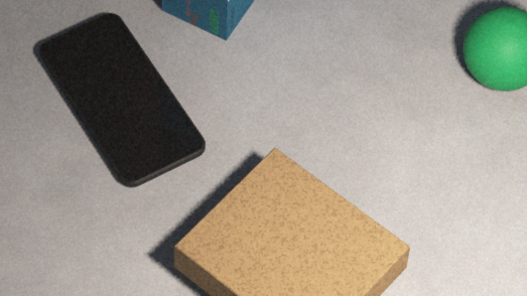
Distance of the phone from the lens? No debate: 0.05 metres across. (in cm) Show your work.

Real span ≈ 5.0 cm, as given
Opposite edges: (84, 123), (159, 74)
Span in pixels = sqrt((159 - 84)^2 + (123 - 74)^2) = 90 px
Focal length ≈ 2050 px
Distance from the camera = focal length * real span / span in pixels = 2050 * 5.0 / 90 = 113.9 cm
